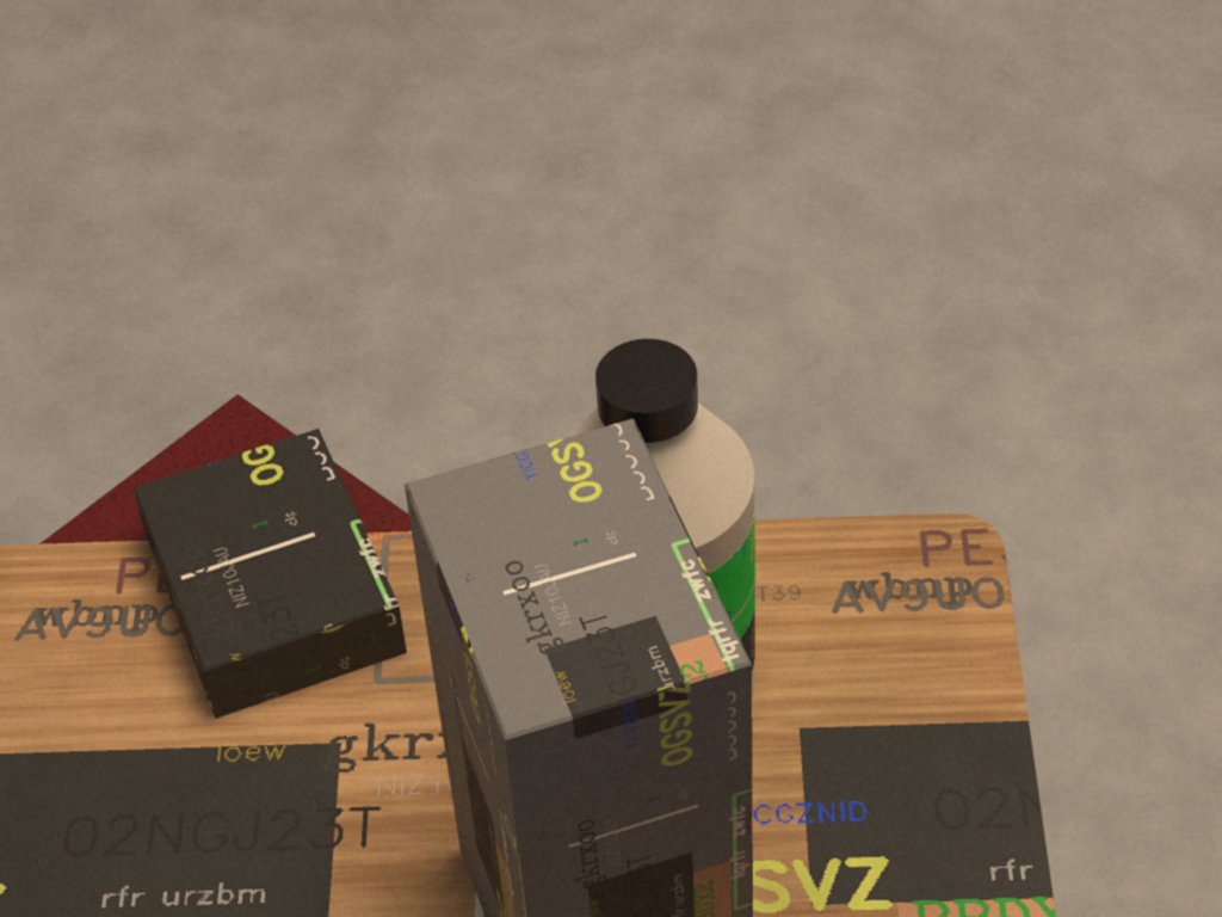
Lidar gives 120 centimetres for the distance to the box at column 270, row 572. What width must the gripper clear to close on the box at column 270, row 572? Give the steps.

Distance from the camera ≈ 120.0 cm (from the question)
Edge pixels: (171, 604), (367, 537)
Size in the image = √((367 − 171)² + (604 − 537)²) = 207 px
Focal length ≈ 2660 px
Real size = distance from the camera × size in the image / focal length = 120.0 × 207 / 2660 = 9.3 cm
